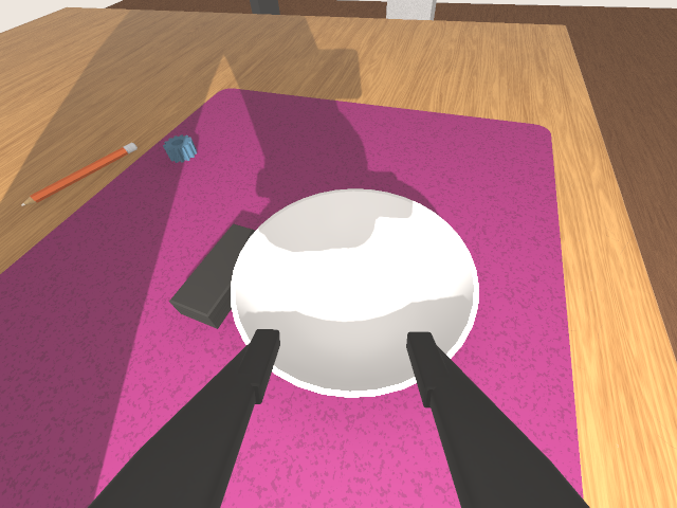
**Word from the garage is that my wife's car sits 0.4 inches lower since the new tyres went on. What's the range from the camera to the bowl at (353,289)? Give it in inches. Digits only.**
9.2

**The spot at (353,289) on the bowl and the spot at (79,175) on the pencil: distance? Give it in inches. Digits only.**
12.9

